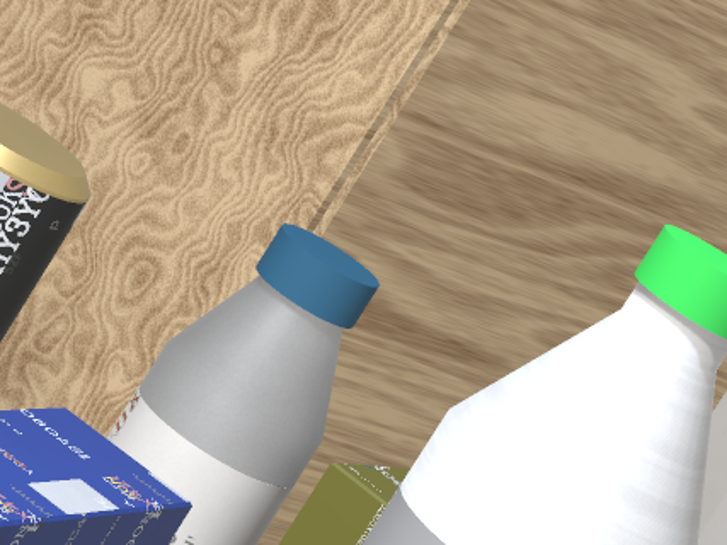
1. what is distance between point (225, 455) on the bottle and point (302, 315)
Measured point to point, point (225, 455) on the bottle and point (302, 315) are 0.041 metres apart.
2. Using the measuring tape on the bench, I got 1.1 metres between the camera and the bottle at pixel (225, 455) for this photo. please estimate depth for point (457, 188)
The camera is separated from point (457, 188) by 1.279 metres.
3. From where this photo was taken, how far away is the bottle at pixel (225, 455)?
The distance between the lens and the bottle at pixel (225, 455) is 1.1 metres.
